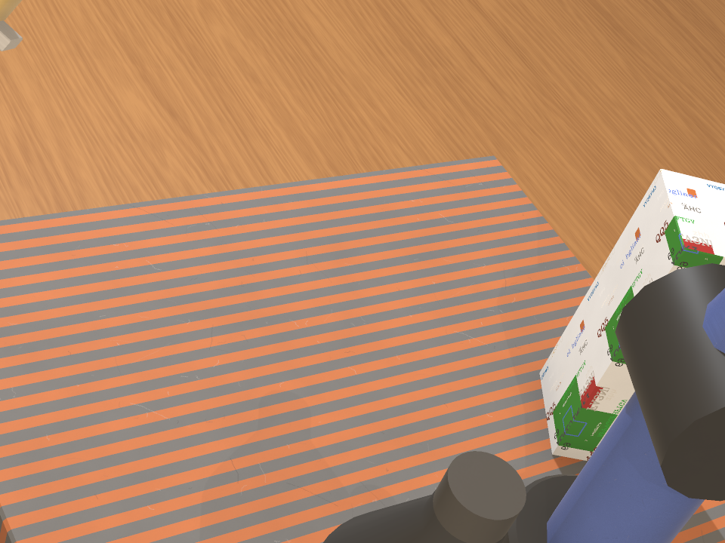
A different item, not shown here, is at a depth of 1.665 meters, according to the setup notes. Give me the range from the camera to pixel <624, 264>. It's about 0.874 meters away.
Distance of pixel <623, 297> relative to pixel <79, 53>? My estimate is 1.636 meters.
